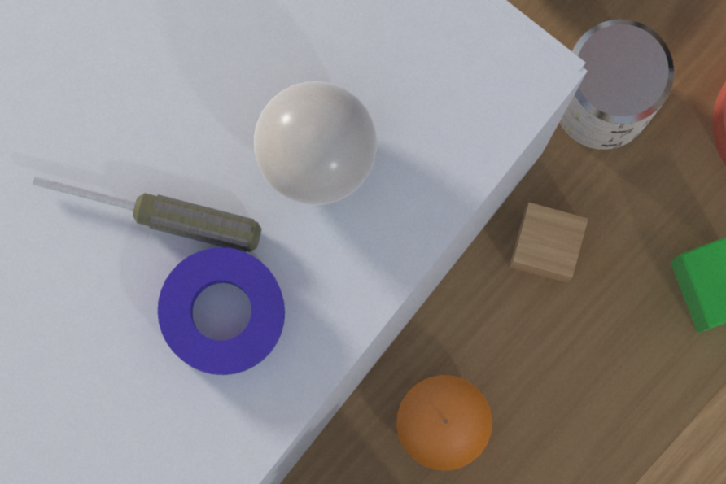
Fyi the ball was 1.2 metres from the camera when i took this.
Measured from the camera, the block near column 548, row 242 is 1.5 metres away.
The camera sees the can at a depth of 1.5 metres.
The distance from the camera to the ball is 1.2 metres.
